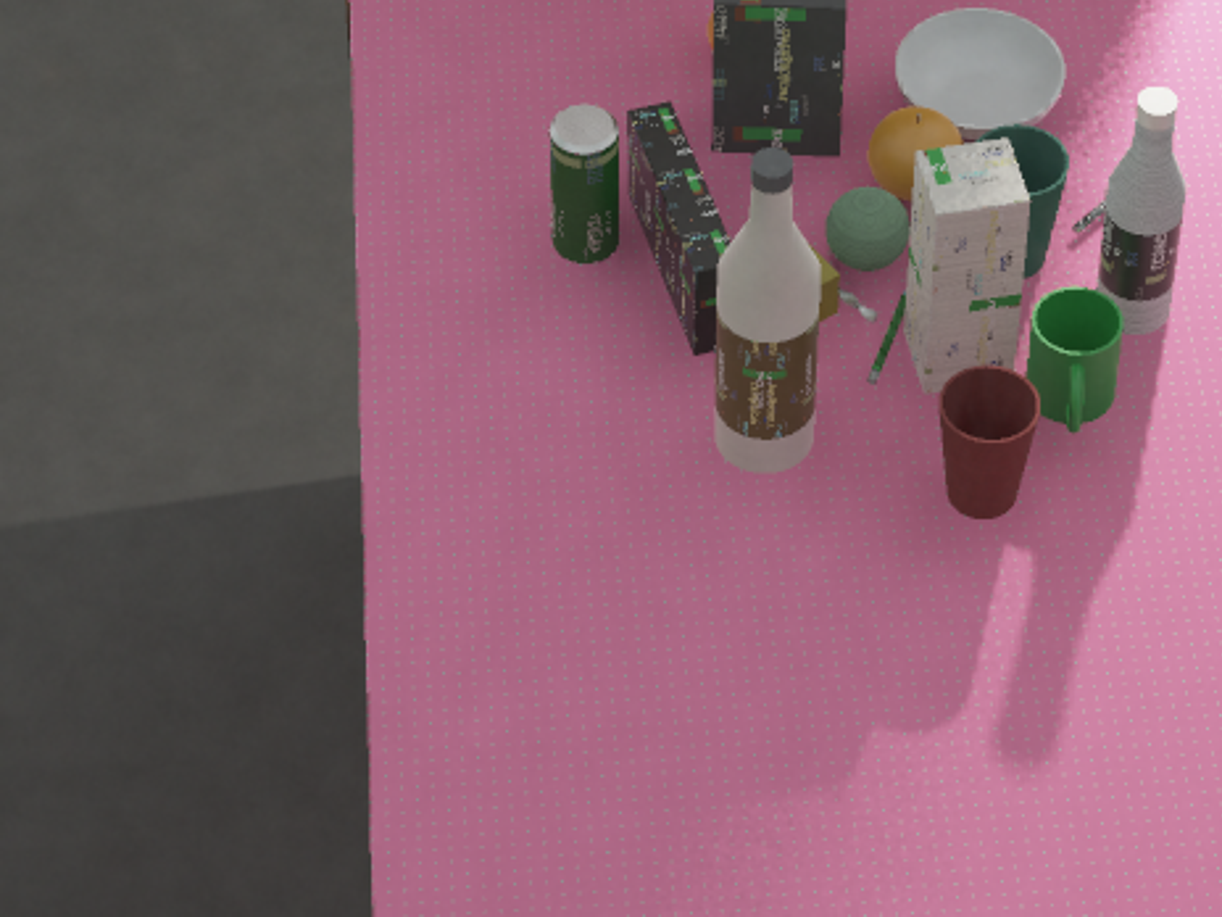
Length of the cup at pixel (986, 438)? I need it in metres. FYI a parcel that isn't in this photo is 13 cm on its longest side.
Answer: 0.11
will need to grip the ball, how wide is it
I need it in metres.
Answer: 0.07
